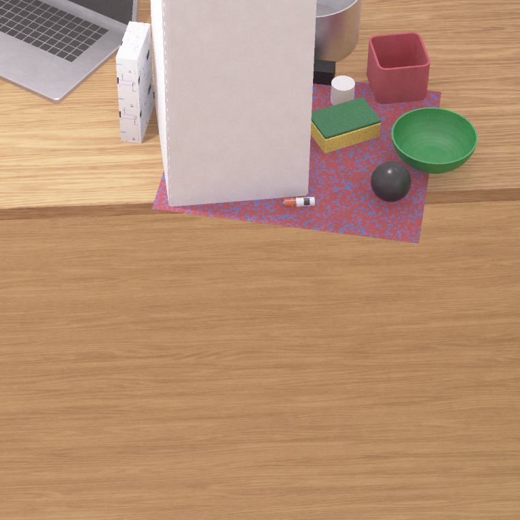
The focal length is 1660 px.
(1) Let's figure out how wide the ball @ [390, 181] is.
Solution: approx. 0.2 ft
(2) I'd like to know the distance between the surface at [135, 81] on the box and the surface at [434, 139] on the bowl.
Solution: approx. 1.7 ft
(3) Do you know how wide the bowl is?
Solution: approx. 0.5 ft
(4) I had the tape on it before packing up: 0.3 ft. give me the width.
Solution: 0.3 ft
